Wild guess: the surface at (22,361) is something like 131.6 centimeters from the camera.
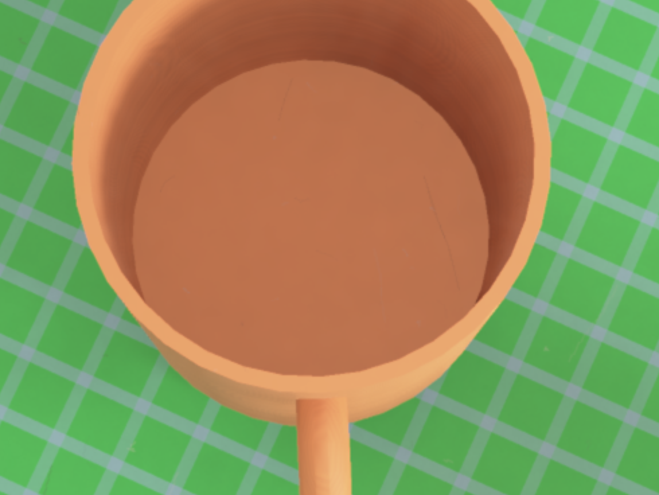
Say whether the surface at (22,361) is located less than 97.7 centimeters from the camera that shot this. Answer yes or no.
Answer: Yes
